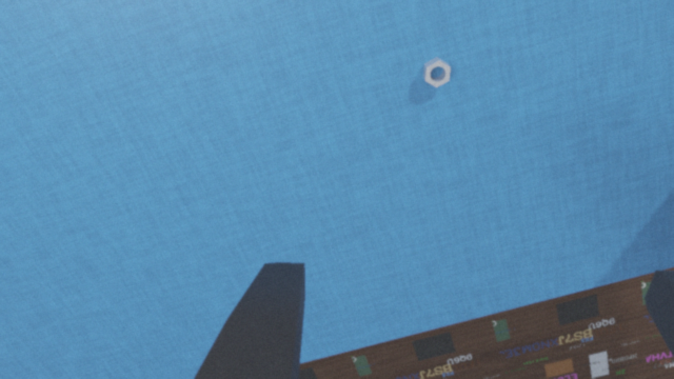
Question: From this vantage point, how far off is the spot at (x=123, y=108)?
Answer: About 39.4 centimeters.

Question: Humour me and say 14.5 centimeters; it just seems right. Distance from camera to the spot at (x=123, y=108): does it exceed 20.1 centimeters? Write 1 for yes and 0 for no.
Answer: 1

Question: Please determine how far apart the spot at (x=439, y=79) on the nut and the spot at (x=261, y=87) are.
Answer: About 12.1 centimeters.

